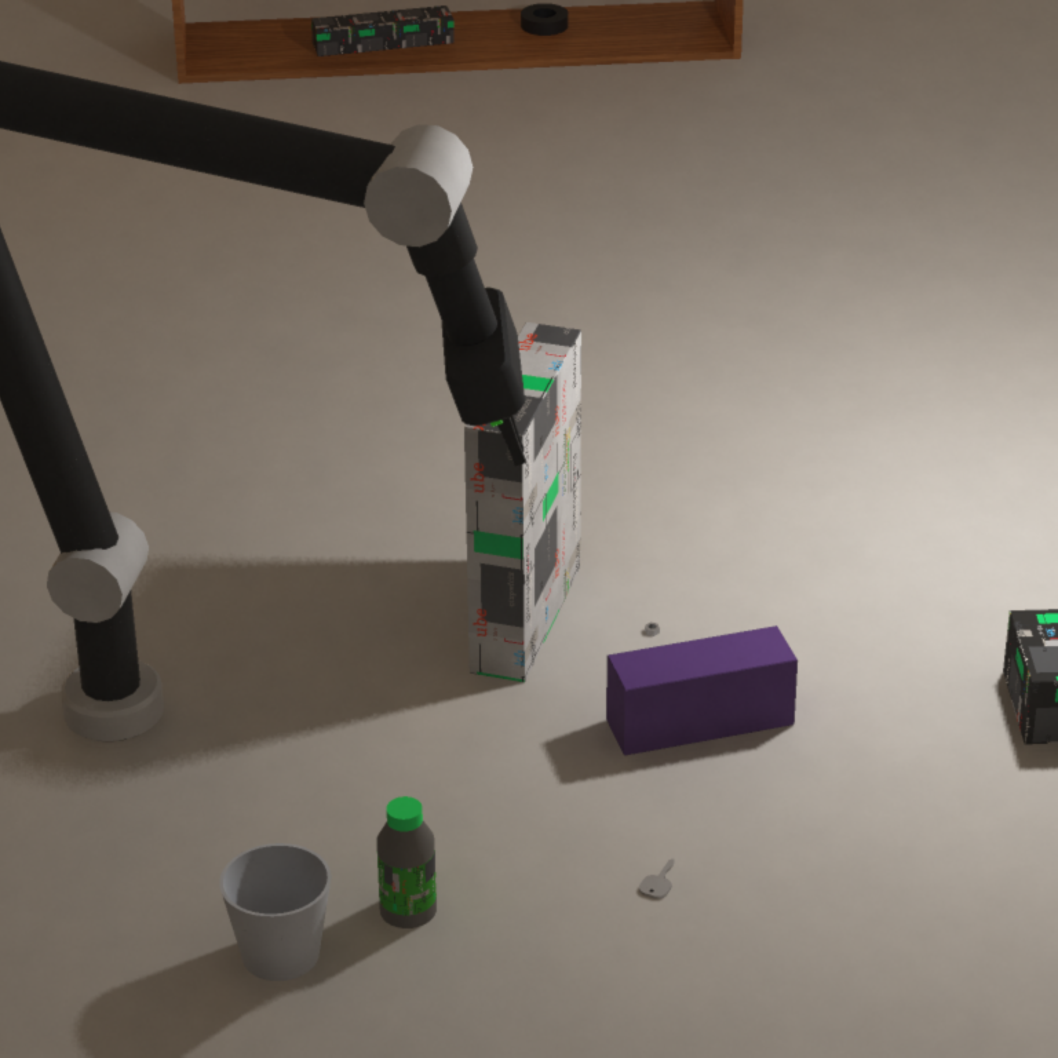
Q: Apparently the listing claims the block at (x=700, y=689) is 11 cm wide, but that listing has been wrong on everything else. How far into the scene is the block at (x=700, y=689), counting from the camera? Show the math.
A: Real size ≈ 9.2 cm
Endpoints: (693, 641), (710, 739)
Size in pixels = √((710 - 693)² + (739 - 641)²) = 99 px
Focal length ≈ 2900 px
Distance from the camera = focal length · real size / size in pixels = 2900 · 9.2 / 99 = 269.5 cm
